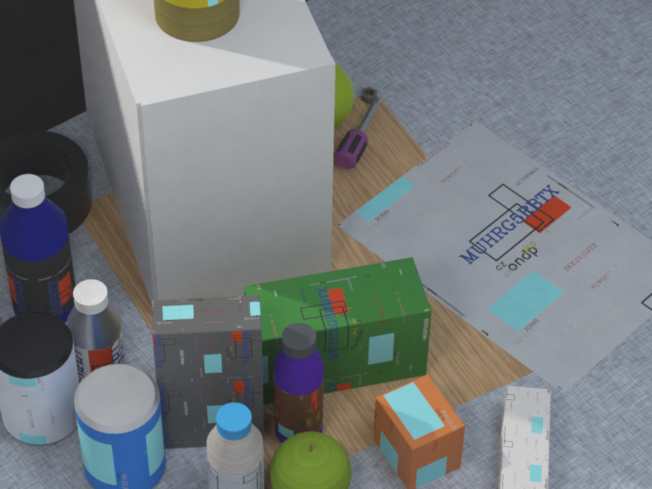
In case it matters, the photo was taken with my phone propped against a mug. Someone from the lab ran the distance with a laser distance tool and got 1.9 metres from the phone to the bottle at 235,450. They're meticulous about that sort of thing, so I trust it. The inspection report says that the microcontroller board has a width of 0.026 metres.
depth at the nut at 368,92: 2.4 metres.
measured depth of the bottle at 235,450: 1.9 metres.
